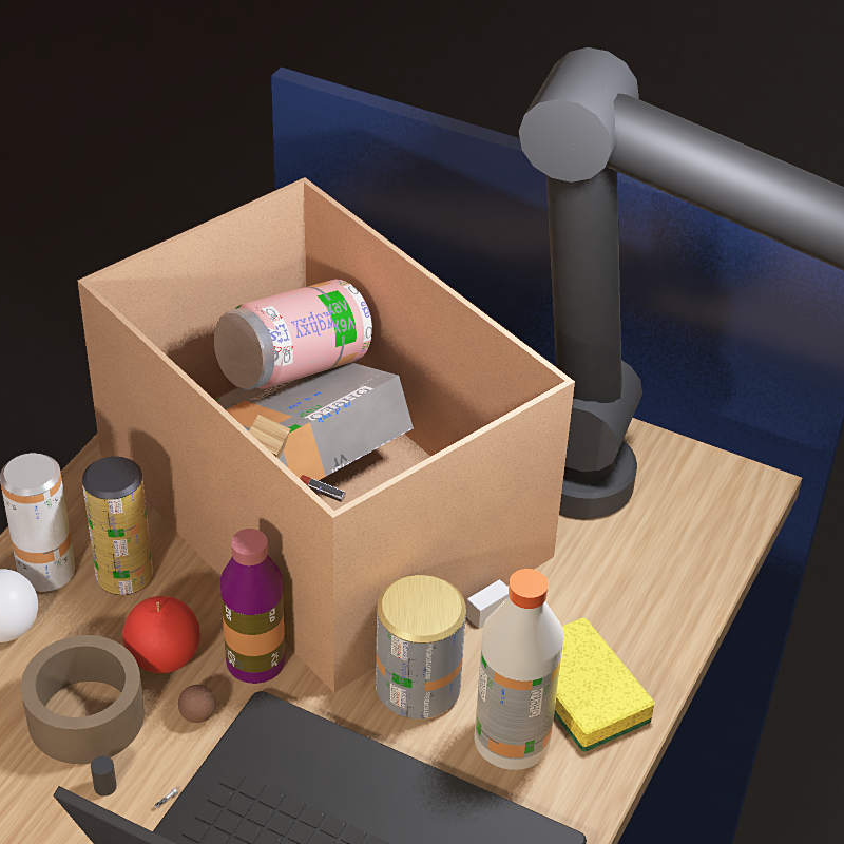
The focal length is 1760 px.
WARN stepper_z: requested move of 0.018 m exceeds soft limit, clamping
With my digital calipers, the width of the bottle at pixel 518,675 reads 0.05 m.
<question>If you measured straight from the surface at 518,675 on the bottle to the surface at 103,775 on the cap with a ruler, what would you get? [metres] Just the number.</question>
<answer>0.28</answer>
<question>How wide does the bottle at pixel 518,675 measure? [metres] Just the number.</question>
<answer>0.05</answer>
